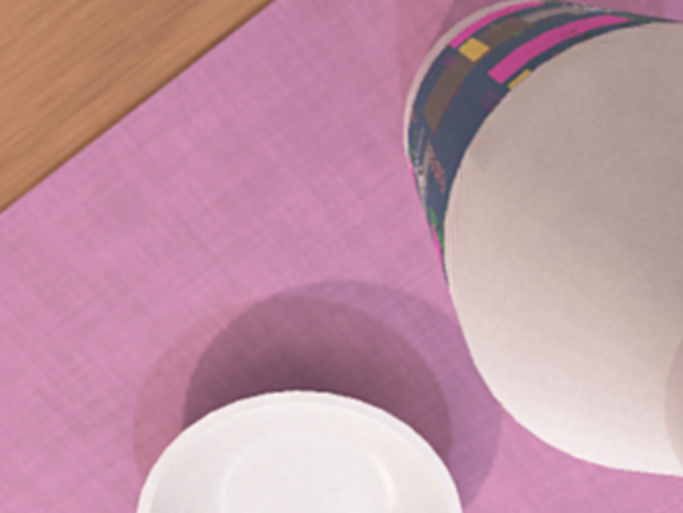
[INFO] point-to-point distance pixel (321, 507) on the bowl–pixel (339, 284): 66 millimeters
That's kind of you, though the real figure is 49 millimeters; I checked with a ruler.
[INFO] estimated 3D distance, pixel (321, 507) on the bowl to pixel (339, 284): 49 millimeters
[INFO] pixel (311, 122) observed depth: 160 millimeters
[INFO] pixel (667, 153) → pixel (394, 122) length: 94 millimeters
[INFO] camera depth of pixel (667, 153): 69 millimeters
